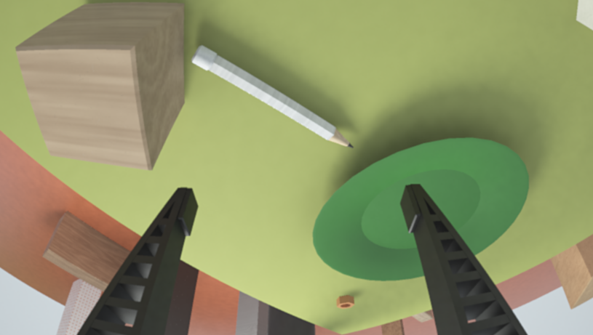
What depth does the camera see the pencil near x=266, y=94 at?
The range from the camera to the pencil near x=266, y=94 is 15.6 cm.
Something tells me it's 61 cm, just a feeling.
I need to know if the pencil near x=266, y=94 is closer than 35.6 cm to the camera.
Yes.
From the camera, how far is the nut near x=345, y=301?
In camera coordinates, the nut near x=345, y=301 has a depth of 34.6 cm.
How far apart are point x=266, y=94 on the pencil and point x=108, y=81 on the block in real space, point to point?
Straight-line distance, point x=266, y=94 on the pencil to point x=108, y=81 on the block: 8.1 cm.
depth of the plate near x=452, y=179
The plate near x=452, y=179 sits 20.8 cm from the camera.
